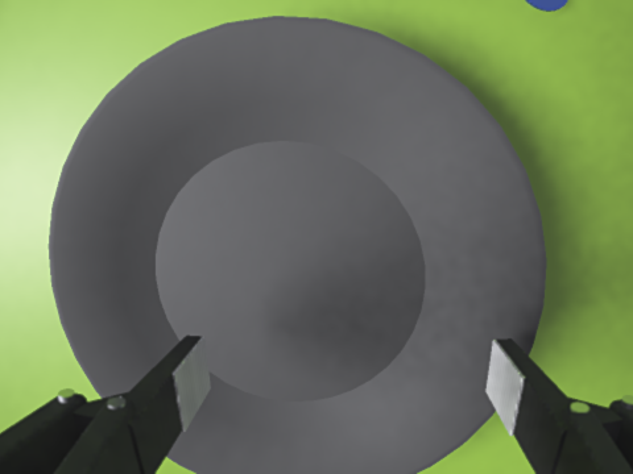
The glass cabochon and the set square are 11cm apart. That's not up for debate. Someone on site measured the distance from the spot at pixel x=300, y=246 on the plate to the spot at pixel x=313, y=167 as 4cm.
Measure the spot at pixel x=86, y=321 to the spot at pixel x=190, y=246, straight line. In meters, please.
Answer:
Approximately 0.076 meters
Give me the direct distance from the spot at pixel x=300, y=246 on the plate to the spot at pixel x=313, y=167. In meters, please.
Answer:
0.04 meters
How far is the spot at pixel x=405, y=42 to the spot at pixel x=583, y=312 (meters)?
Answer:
Approximately 0.18 meters
